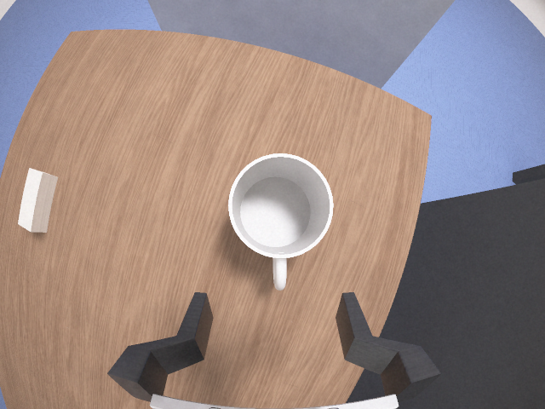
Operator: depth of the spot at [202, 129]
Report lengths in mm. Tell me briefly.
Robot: It's roughly 295 millimetres from the lens.
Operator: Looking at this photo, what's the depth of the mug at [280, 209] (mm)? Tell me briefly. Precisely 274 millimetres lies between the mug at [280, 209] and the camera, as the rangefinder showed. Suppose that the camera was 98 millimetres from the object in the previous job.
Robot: You said it's 274 millimetres.
